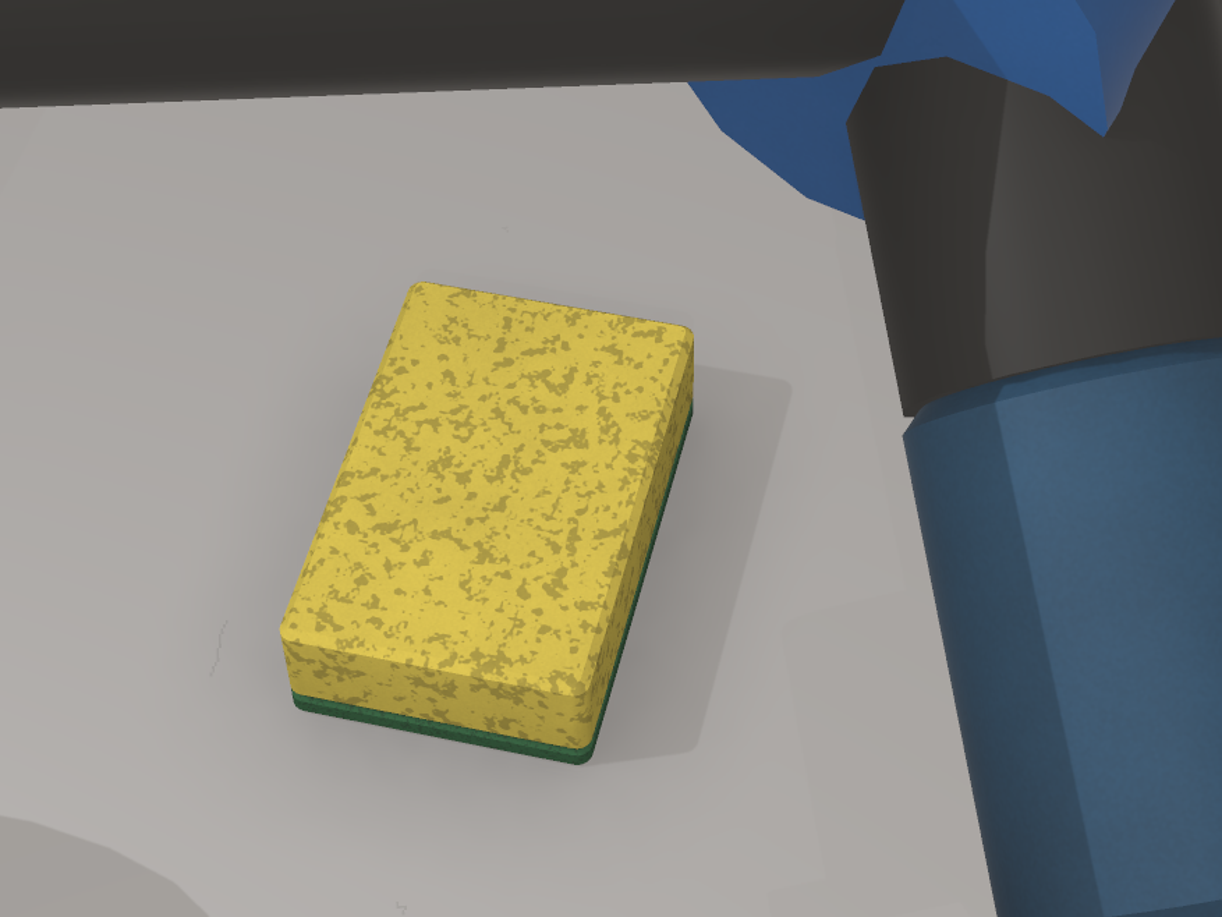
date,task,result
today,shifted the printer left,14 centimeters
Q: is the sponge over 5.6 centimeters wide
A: yes
